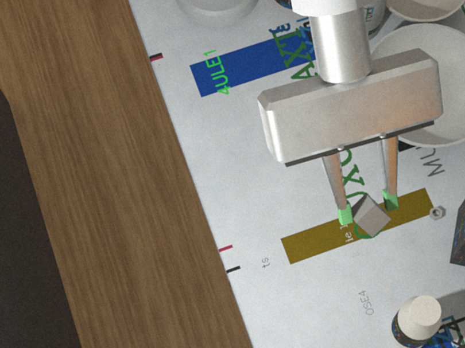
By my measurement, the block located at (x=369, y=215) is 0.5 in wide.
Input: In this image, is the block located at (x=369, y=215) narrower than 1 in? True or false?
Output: True
